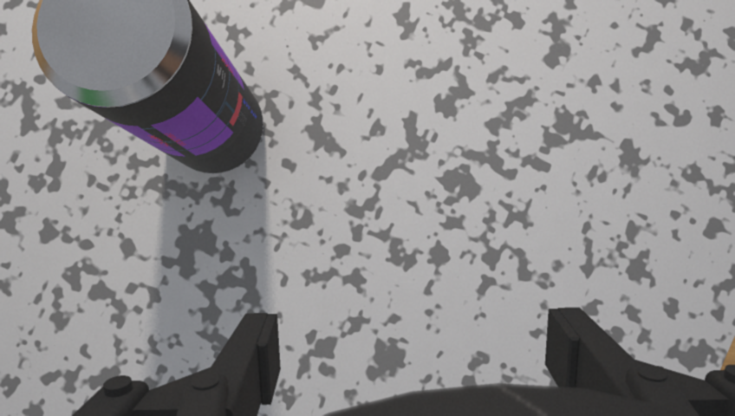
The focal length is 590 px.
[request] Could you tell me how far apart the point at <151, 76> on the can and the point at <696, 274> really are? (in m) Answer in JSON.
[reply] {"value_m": 0.283}
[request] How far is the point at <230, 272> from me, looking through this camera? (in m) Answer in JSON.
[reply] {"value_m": 0.315}
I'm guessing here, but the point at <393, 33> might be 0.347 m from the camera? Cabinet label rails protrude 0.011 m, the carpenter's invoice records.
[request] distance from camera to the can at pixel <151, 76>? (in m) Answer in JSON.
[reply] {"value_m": 0.189}
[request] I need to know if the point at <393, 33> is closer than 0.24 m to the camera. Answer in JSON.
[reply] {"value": false}
